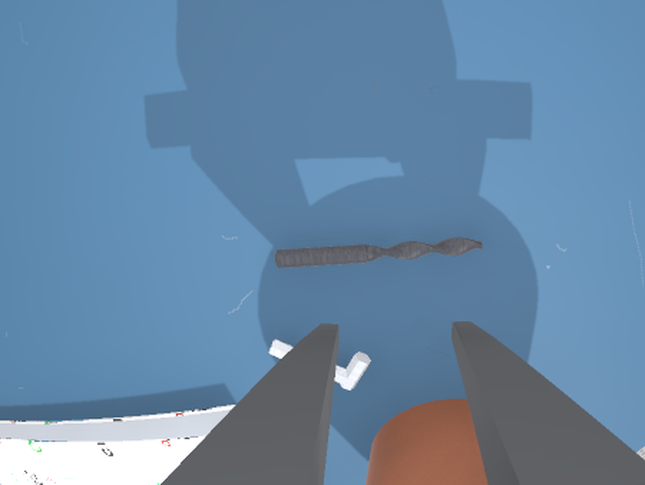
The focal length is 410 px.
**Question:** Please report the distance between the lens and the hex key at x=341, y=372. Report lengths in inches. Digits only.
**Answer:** 5.5

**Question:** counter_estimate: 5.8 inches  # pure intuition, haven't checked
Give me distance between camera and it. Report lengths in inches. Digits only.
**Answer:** 5.5

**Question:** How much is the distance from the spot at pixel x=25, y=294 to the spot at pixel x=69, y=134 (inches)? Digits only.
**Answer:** 3.2

